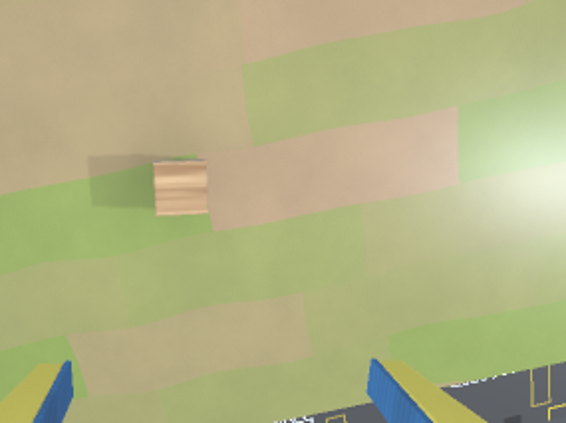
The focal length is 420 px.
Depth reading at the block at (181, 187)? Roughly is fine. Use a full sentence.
The block at (181, 187) has a depth from the camera of 23 cm.
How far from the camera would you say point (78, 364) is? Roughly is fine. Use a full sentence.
Relative to the camera, point (78, 364) sits at a depth of 25 cm.
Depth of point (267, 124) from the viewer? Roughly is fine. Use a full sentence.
Point (267, 124) sits 26 cm from the camera.
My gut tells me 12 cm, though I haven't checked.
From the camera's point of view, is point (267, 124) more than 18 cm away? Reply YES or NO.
YES
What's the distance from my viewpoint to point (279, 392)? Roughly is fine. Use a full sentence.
Point (279, 392) has a depth from the camera of 30 cm.
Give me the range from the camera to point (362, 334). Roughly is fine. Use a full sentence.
Point (362, 334) sits 31 cm from the camera.
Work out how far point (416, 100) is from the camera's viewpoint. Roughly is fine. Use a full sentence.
The depth of point (416, 100) is 29 cm.
